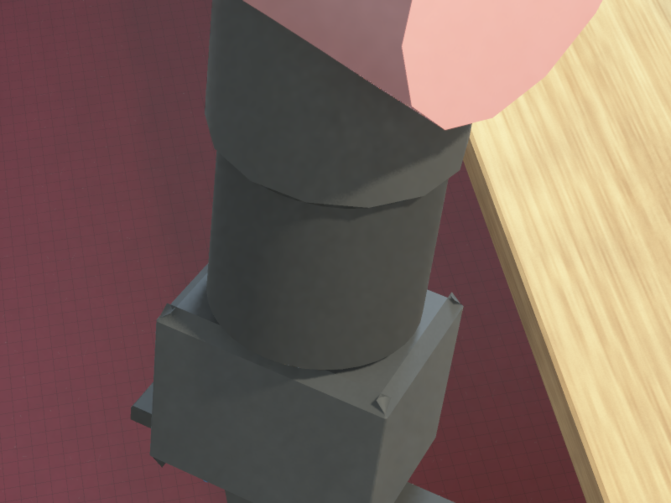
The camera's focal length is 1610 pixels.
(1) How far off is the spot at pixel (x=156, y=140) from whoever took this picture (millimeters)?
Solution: 2209 millimetres
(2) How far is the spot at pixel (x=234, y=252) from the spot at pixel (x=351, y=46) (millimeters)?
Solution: 87 millimetres
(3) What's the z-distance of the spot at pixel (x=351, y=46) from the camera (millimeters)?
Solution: 317 millimetres
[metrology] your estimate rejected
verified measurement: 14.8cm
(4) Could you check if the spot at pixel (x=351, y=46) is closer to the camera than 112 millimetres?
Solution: no
